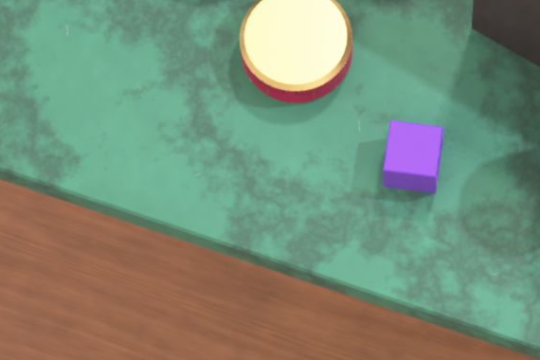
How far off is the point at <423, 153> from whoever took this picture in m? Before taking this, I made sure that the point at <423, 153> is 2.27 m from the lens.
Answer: 2.27 m
